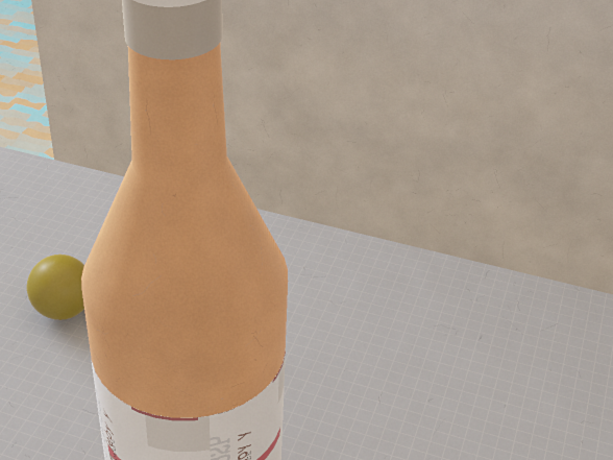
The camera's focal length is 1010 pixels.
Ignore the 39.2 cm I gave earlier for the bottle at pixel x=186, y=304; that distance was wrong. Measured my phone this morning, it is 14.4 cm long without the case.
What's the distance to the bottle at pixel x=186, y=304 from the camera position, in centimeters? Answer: roughly 33.6 cm
